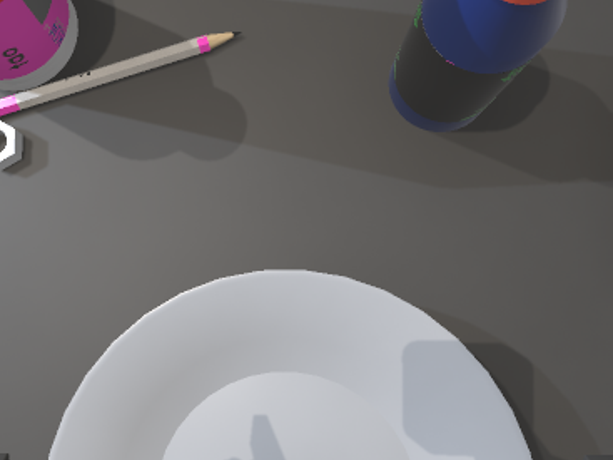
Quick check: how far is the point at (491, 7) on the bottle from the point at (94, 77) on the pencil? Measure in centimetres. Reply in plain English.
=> It comes to 17.7 cm.
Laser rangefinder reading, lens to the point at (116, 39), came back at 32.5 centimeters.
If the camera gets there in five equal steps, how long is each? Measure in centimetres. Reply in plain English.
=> That would be 6.5 cm.
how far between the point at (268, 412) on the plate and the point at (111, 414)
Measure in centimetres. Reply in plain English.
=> Straight line: 6.6 cm.
